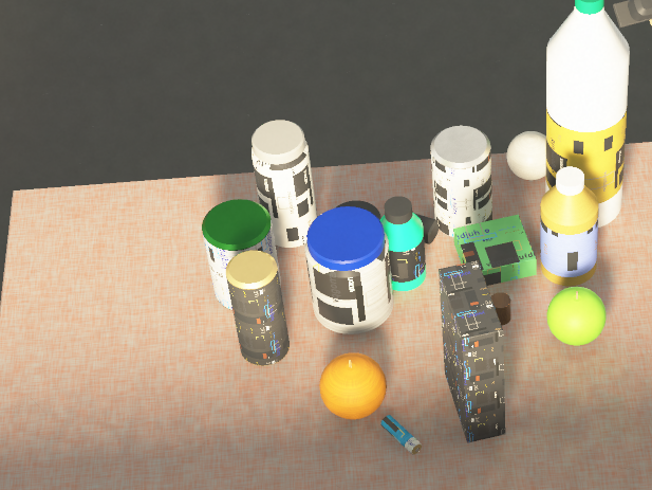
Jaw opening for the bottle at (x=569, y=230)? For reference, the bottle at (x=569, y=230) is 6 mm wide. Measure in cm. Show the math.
6 mm can't be right, so I'll go by the picture.
Depth ≈ 197.0 cm
Edge pixels: (540, 225), (597, 227)
Apparent size = sqrt((597 - 540)^2 + (227 - 225)^2) = 57 px
Focal length ≈ 1830 px
Actual size = depth * apparent size / focal length = 197.0 * 57 / 1830 = 6.1 cm
